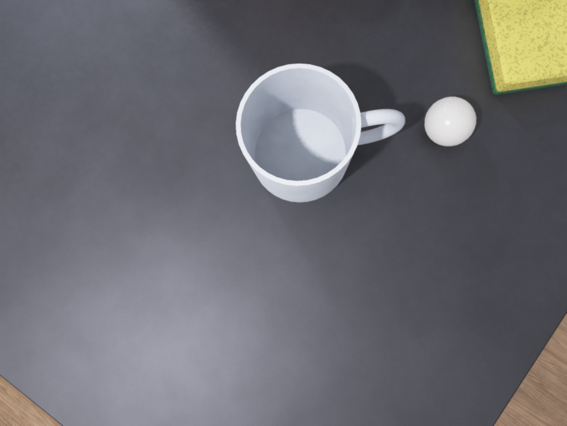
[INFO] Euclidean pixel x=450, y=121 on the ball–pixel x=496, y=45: 80 millimetres
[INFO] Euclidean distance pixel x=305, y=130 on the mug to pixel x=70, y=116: 206 millimetres
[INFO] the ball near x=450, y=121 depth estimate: 322 millimetres
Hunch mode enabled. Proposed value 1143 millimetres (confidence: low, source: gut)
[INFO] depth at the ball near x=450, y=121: 322 millimetres
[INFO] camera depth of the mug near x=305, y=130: 360 millimetres
